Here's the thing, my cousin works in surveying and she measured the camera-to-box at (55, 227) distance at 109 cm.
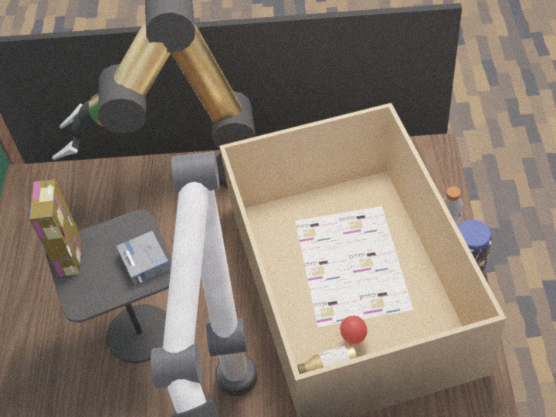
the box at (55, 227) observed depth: 109 cm
